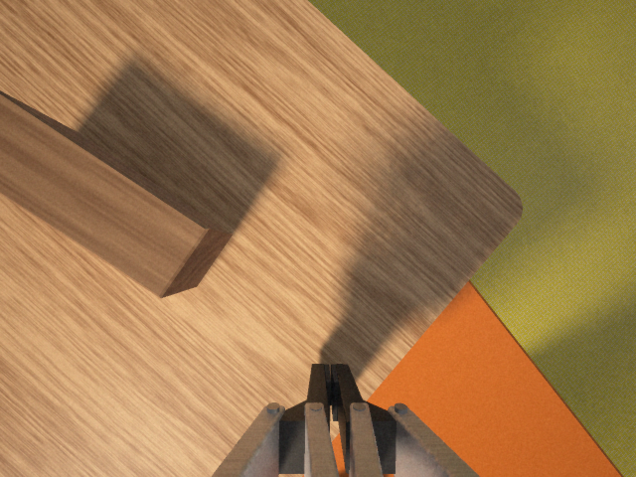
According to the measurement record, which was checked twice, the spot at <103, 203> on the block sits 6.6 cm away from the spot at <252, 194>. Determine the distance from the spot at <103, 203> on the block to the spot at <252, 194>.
The spot at <103, 203> on the block and the spot at <252, 194> are 6.6 cm apart.

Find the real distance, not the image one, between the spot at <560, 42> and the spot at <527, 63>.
The direct distance between the spot at <560, 42> and the spot at <527, 63> works out to 13.1 cm.

